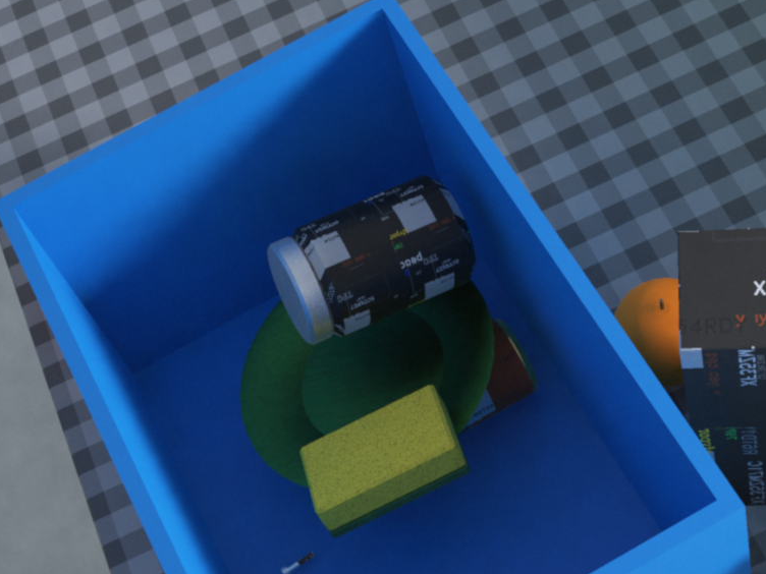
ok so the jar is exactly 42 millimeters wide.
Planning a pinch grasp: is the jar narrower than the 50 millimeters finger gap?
yes
